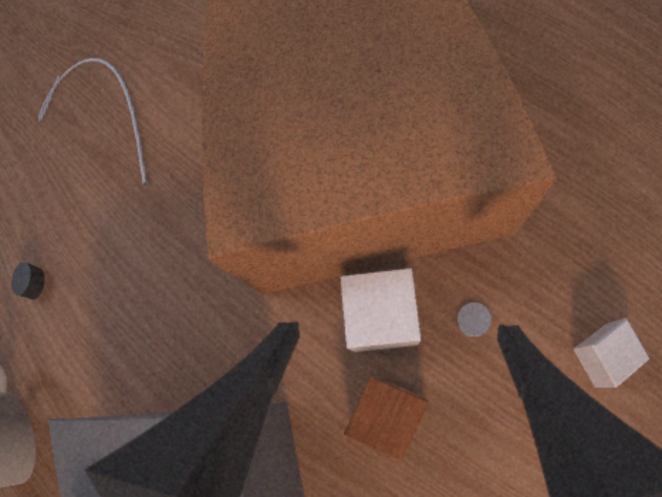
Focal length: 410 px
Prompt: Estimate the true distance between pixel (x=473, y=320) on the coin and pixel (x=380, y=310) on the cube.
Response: 6.5 centimetres

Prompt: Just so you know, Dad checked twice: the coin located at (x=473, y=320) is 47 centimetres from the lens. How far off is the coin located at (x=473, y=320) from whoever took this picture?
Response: 47 centimetres

